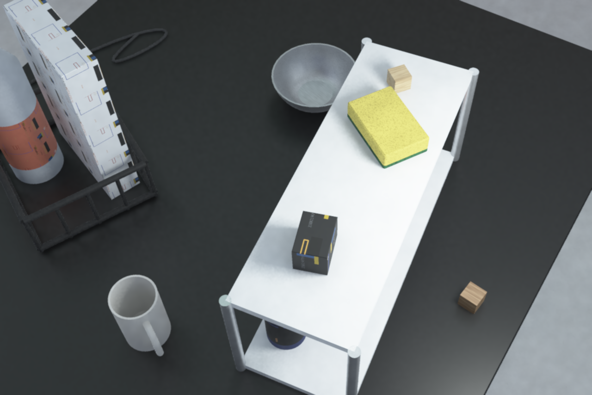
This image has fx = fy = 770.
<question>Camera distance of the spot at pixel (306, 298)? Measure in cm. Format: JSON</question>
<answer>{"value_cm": 95.6}</answer>
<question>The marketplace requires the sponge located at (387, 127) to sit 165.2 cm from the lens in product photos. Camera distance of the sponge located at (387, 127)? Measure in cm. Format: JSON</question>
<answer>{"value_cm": 106.7}</answer>
